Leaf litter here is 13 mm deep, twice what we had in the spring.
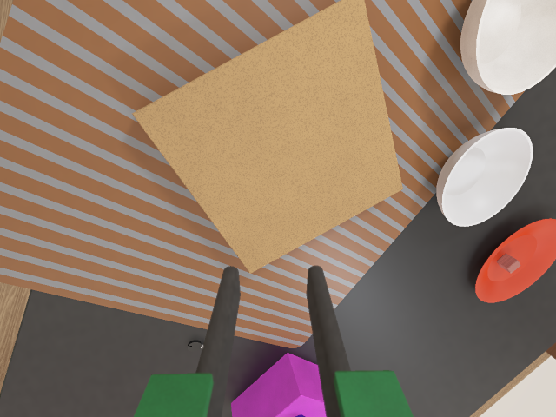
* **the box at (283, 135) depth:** 230 mm
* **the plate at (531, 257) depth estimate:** 469 mm
